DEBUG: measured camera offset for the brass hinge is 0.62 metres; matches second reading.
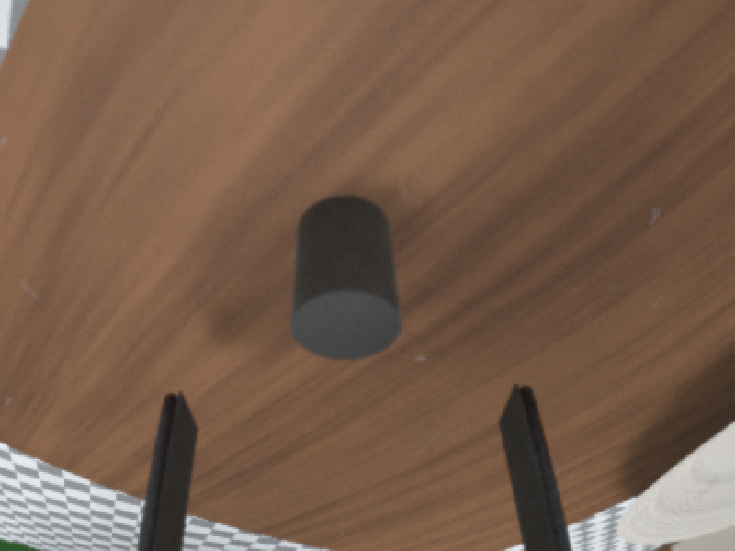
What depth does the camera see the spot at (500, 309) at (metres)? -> 0.118 metres.
